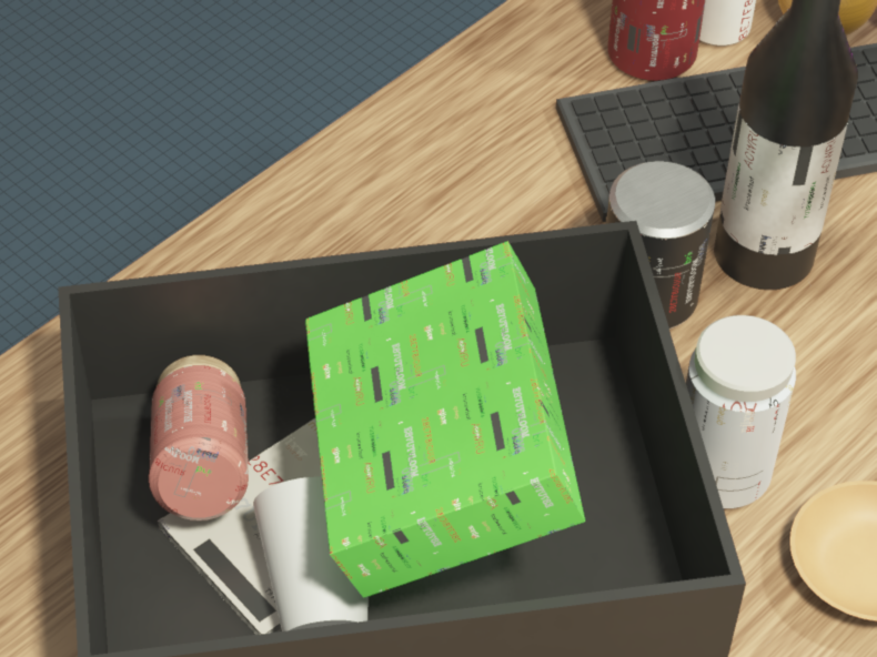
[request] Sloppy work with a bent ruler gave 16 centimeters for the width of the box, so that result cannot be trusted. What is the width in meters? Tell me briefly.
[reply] I'd estimate 0.15 meters.
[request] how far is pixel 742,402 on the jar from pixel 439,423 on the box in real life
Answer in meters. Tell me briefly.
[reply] Around 0.2 meters, point to point.
